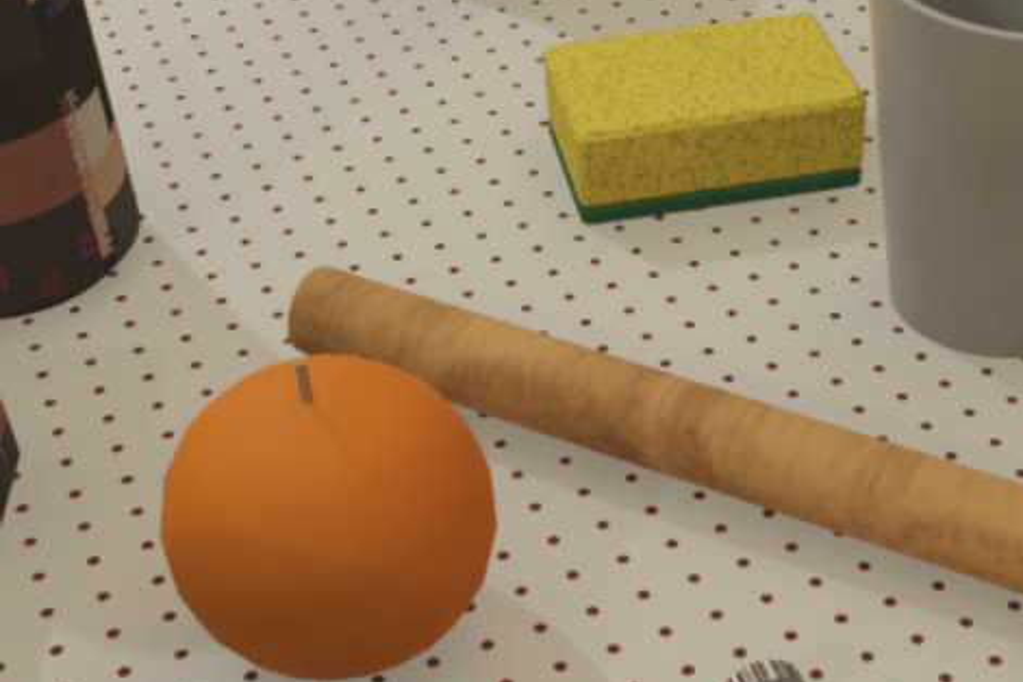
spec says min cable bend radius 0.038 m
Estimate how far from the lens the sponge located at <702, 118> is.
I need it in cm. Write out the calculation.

Actual size ≈ 9.6 cm
Edge pixels: (552, 137), (862, 96)
Size in pixels = √((862 - 552)² + (137 - 96)²) = 313 px
Focal length ≈ 1760 px
Distance = focal length · actual size / size in pixels = 1760 · 9.6 / 313 = 54.0 cm
